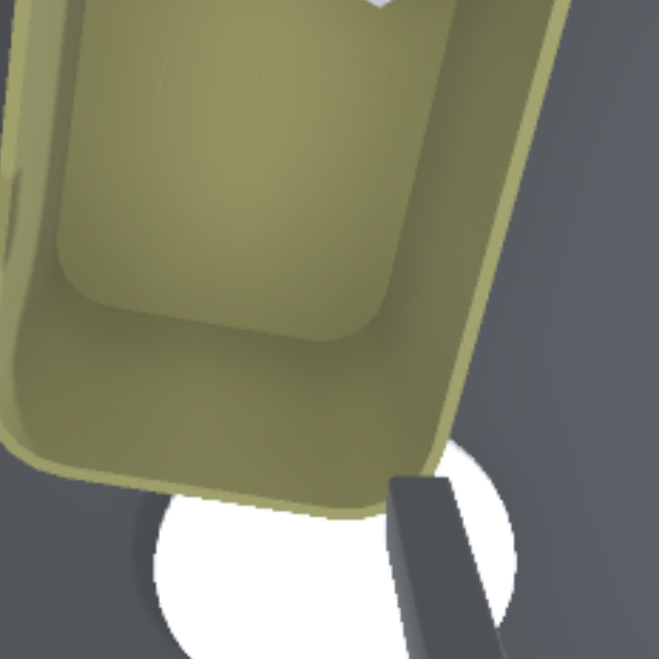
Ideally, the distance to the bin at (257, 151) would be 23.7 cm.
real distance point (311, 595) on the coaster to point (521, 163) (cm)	15.6
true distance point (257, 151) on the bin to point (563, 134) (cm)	6.8
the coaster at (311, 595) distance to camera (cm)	31.1
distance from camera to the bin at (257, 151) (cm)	26.7
